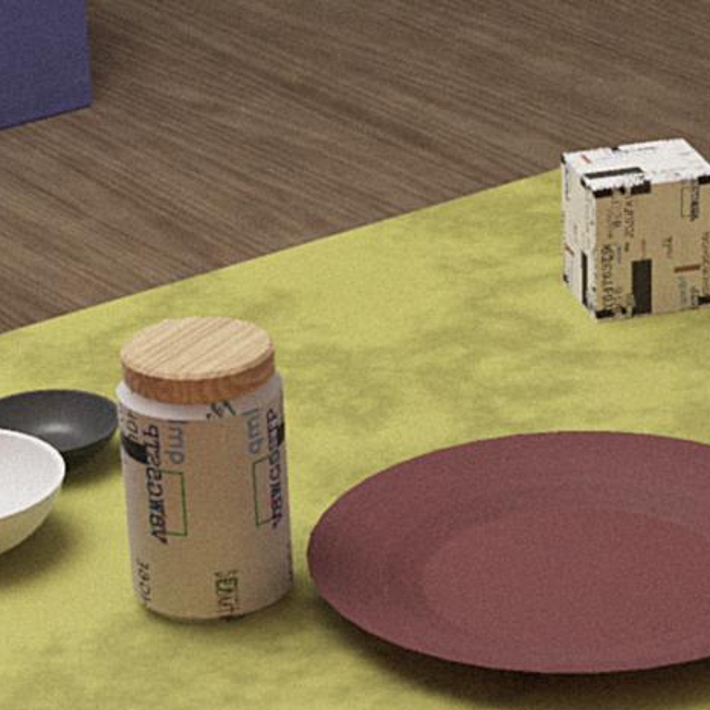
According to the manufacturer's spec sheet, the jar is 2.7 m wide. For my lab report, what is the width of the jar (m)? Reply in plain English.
2.7 m can't be right. It looks like about 0.07 m.
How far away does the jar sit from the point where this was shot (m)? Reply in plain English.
The camera is 1.49 m from the jar.
